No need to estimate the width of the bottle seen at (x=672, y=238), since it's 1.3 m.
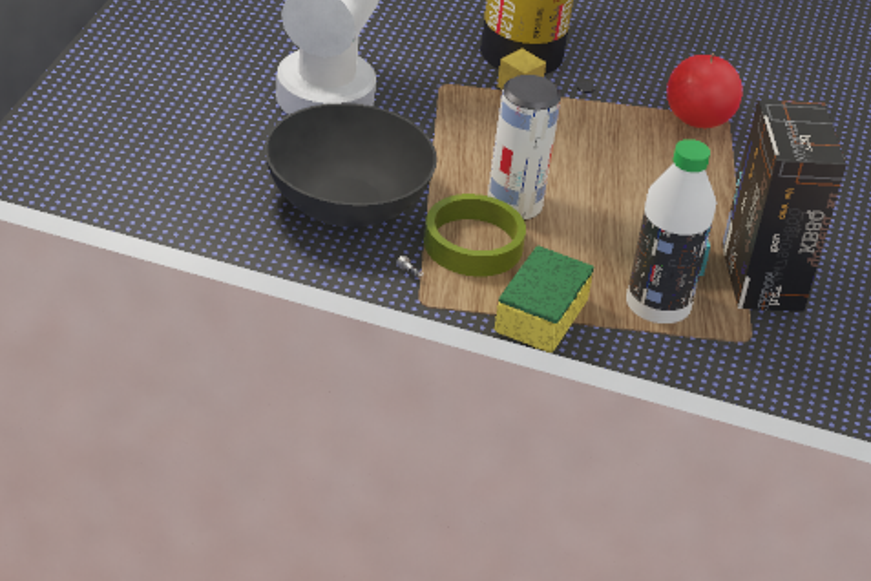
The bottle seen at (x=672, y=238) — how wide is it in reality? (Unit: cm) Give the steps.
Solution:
1.3 m can't be right, so I'll go by the picture.
Depth ≈ 169.7 cm
Edges: (641, 223), (707, 238)
Apparent size = √((707 − 641)² + (238 − 223)²) = 68 px
Focal length ≈ 1960 px
Actual size = depth × apparent size ÷ focal length = 169.7 × 68 ÷ 1960 = 5.9 cm
